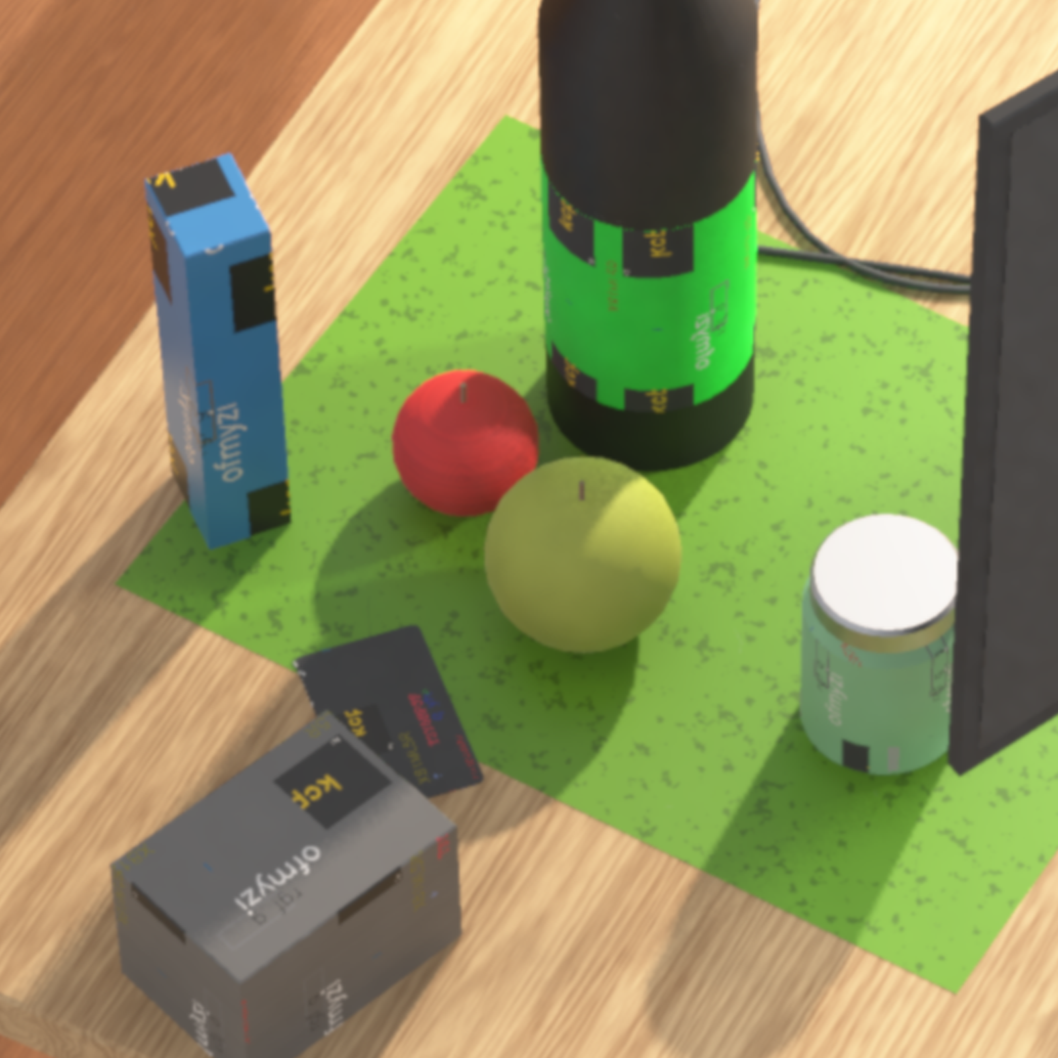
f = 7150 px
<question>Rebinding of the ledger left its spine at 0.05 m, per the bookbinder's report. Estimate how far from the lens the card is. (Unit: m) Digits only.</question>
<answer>2.92</answer>
